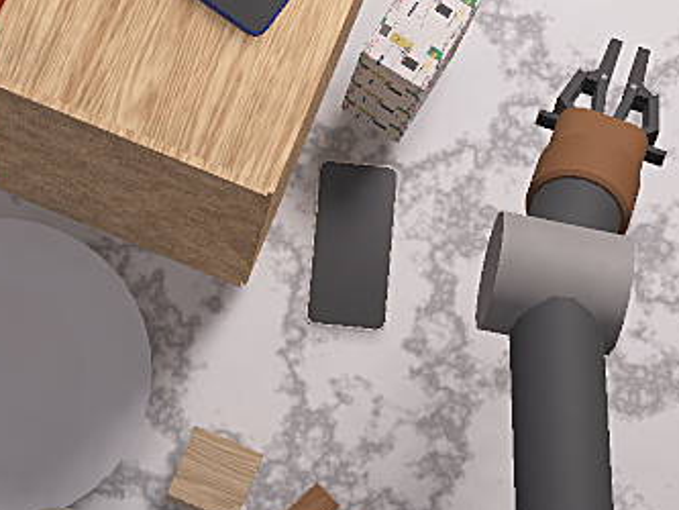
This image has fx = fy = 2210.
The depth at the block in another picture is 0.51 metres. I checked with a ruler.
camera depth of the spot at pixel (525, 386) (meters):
1.36
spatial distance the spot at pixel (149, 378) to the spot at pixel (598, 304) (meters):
0.52
